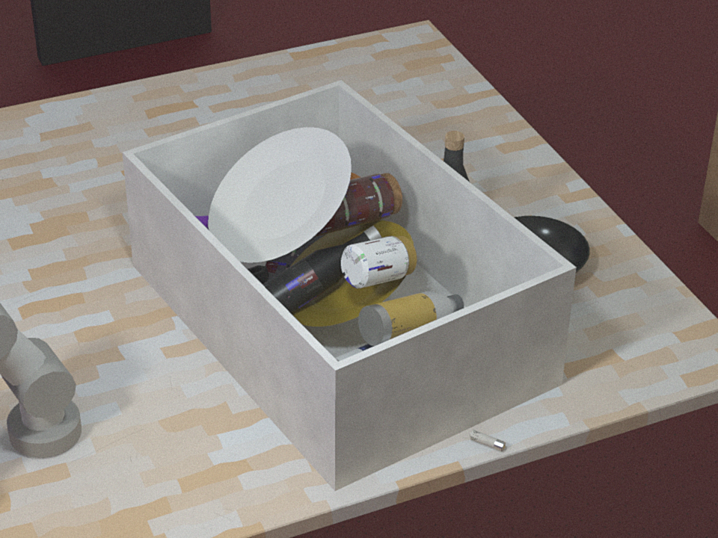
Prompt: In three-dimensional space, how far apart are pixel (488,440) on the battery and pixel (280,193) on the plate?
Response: 50 cm.

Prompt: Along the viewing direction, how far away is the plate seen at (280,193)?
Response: 240 cm.

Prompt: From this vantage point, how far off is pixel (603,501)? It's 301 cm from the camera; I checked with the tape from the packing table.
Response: 301 cm.

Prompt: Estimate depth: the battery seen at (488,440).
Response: 221 cm.

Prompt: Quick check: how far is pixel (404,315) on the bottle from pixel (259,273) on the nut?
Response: 31 cm.

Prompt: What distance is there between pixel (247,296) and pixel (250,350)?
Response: 10 cm.

